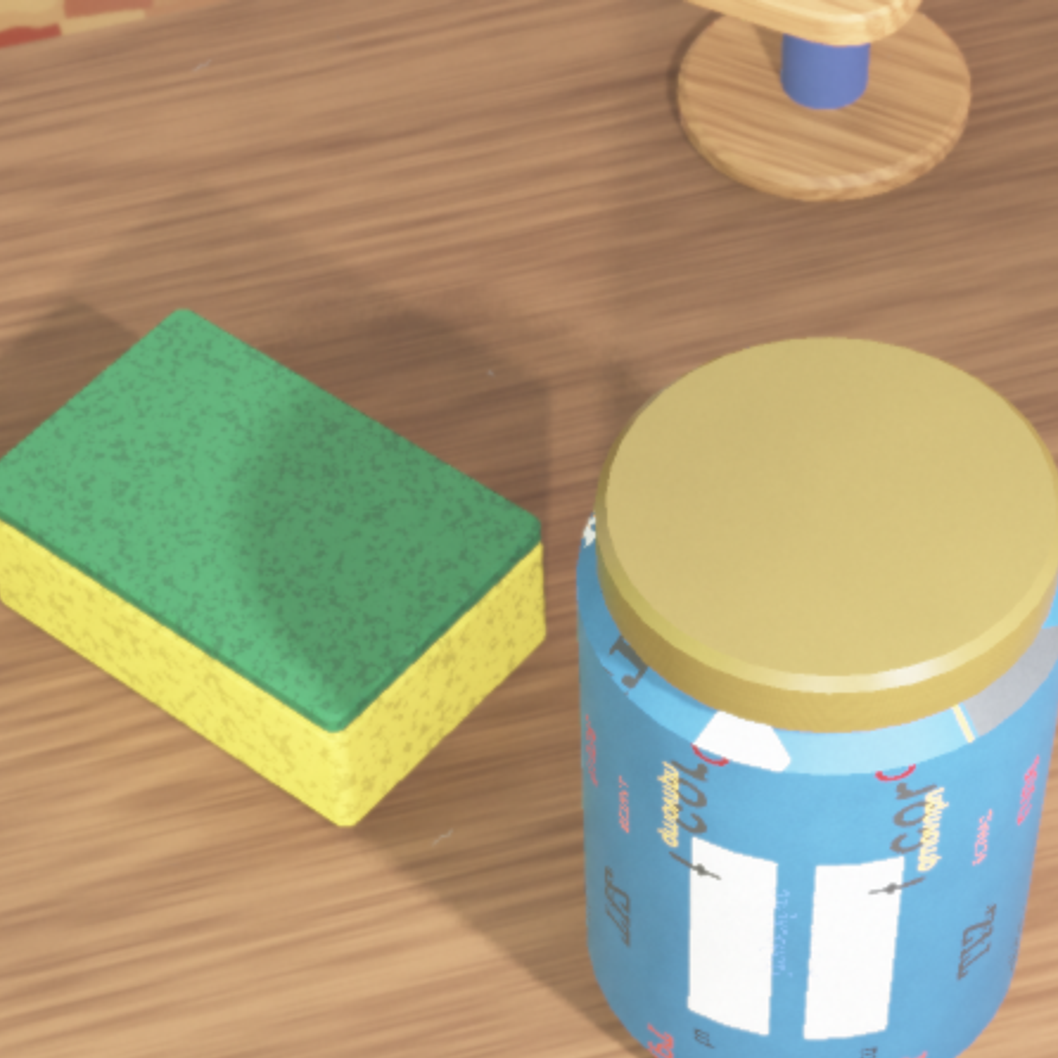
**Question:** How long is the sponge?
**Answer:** about 113 millimeters

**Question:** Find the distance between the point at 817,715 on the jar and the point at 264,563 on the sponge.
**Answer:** about 178 millimeters

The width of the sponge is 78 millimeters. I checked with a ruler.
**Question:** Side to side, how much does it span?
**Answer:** 78 millimeters

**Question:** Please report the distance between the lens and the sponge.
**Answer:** about 712 millimeters

